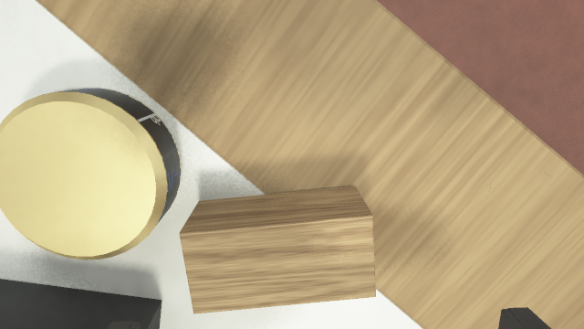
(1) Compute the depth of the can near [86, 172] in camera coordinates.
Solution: about 7.1 inches
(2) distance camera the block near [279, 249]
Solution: about 7.2 inches
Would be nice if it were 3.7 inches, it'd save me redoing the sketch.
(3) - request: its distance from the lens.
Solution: about 7.2 inches
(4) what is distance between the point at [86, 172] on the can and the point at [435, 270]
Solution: about 8.1 inches
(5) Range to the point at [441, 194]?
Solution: about 9 inches
